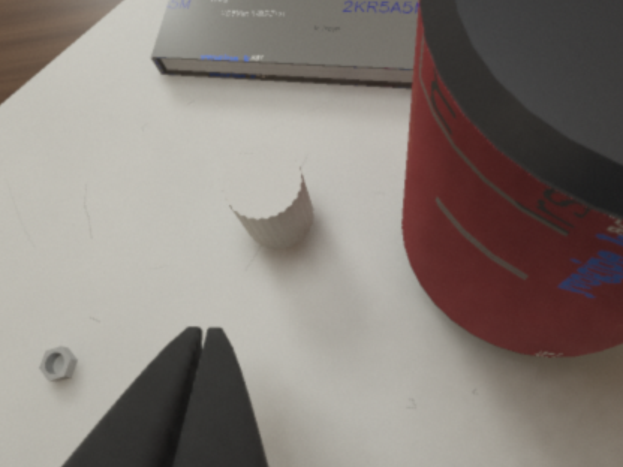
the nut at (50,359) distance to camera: 18 centimeters
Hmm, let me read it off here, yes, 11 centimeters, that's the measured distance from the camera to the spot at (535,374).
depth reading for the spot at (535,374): 11 centimeters
